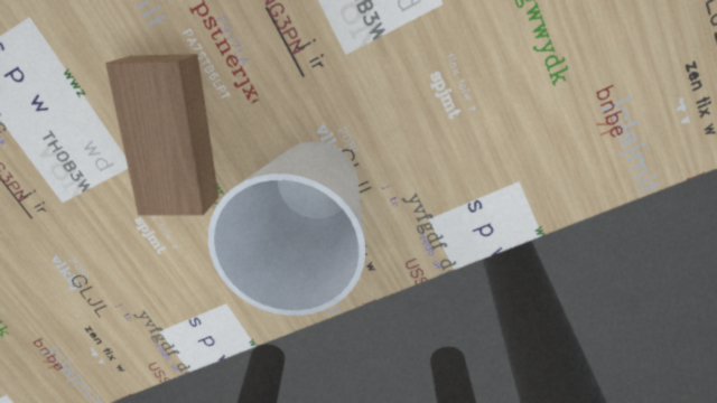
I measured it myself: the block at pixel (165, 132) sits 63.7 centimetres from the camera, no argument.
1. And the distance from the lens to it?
63.7 centimetres
